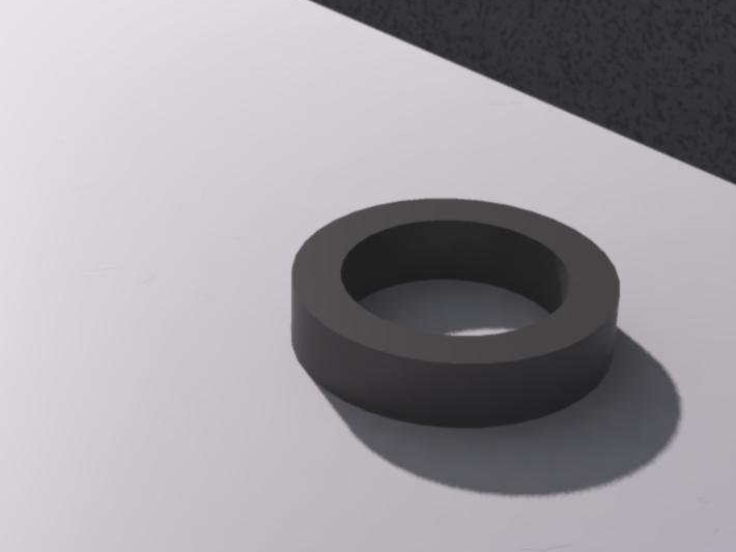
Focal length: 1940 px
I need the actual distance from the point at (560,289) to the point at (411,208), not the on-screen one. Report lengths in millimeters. In the real scene, the point at (560,289) and the point at (411,208) are separated by 62 millimeters, point to point.
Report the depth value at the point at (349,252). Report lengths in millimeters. The point at (349,252) is at a depth of 655 millimeters.
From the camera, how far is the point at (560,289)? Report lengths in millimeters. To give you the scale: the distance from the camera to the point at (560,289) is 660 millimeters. The depth of the point at (560,289) is 660 millimeters.
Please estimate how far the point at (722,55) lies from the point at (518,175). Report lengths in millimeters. From the point at (722,55) to the point at (518,175) it is 345 millimeters.
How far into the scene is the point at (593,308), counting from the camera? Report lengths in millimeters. Measured from the camera, the point at (593,308) is 629 millimeters away.
